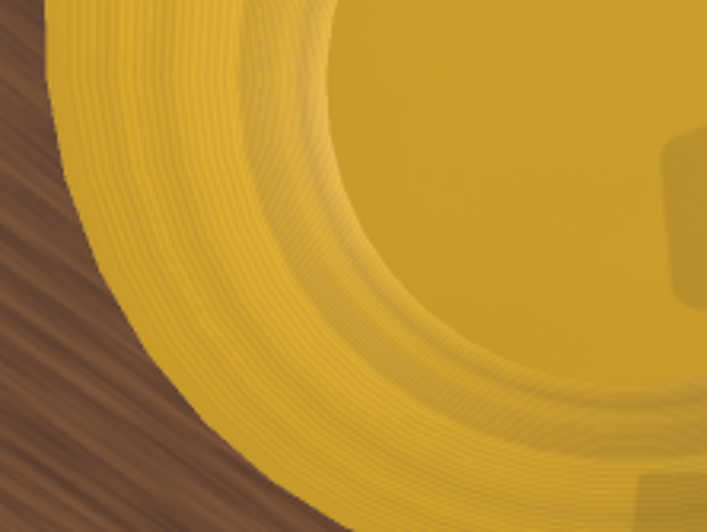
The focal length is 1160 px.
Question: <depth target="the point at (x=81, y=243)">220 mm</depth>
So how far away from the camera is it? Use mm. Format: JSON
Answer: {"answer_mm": 220}

